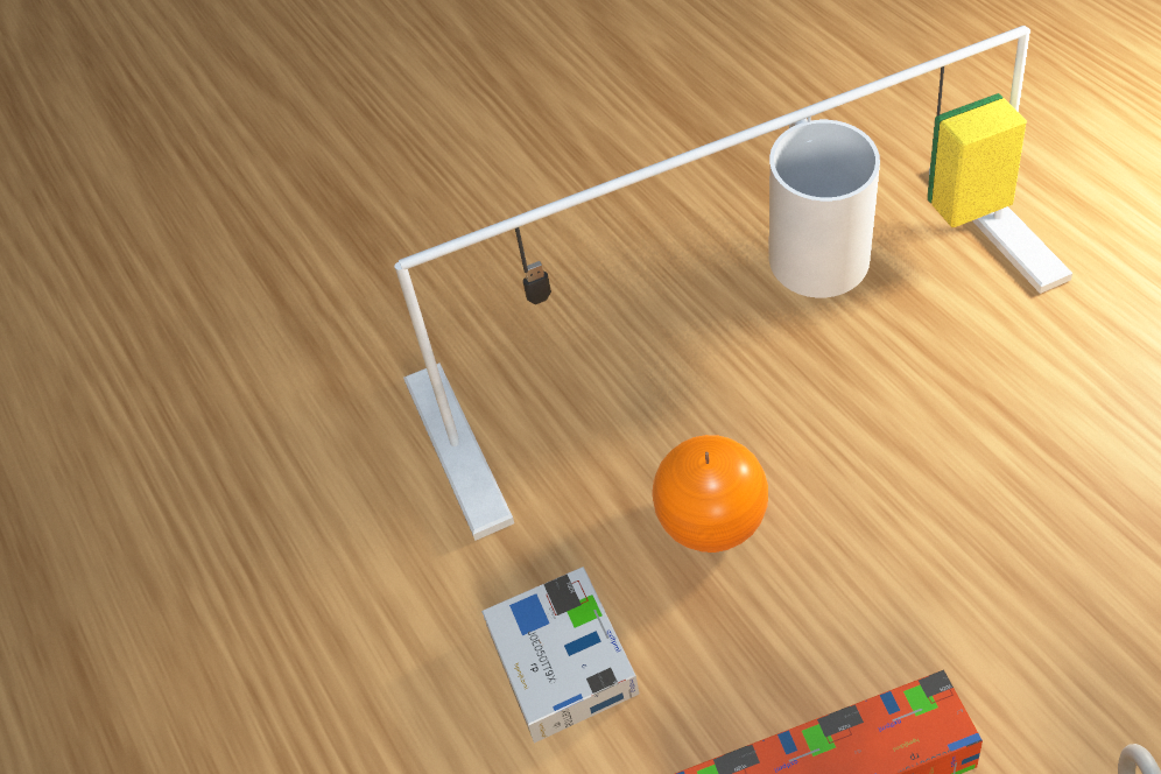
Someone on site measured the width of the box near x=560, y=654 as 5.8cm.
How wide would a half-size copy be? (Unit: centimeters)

2.9cm

